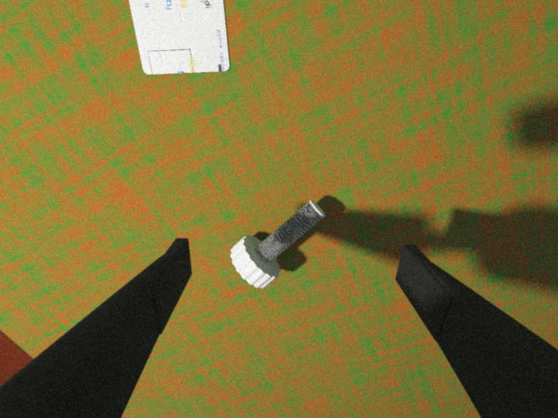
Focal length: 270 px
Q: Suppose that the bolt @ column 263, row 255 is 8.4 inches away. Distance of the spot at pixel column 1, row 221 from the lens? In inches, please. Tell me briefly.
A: That's 9.1 inches.
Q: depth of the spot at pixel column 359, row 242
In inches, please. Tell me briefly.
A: The depth is 9.5 inches.
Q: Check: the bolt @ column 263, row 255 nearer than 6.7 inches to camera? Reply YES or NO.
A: NO
